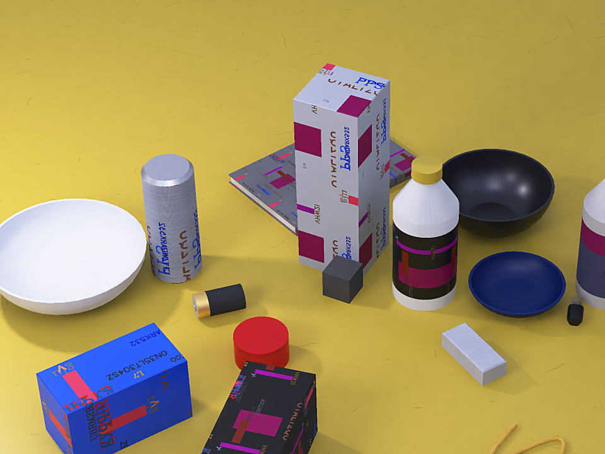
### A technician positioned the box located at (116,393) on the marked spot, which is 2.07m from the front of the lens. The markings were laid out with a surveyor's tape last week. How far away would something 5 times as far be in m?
10.35m

